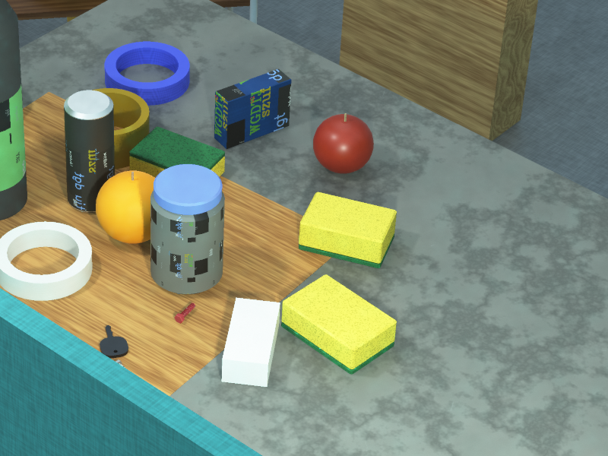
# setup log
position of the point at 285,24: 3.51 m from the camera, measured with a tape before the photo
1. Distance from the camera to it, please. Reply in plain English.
No need to estimate: it's 3.51 m.
